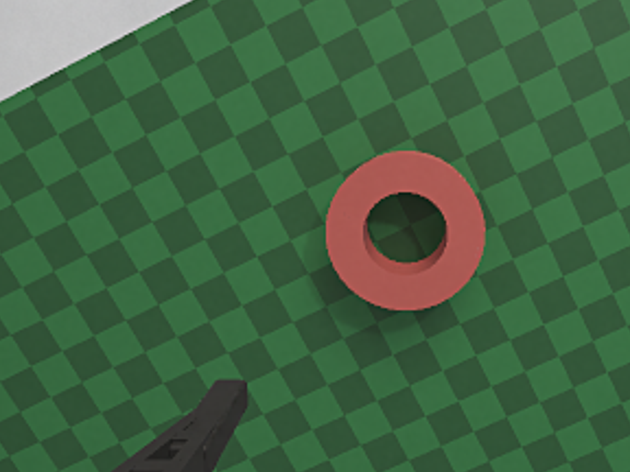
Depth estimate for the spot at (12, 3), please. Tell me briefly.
Close to 26 centimetres.
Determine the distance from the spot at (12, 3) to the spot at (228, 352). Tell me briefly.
Around 16 centimetres.
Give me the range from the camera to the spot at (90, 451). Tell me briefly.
Depth: 29.5 centimetres.
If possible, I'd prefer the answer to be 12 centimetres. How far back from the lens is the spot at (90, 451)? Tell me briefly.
Roughly 29.5 centimetres.
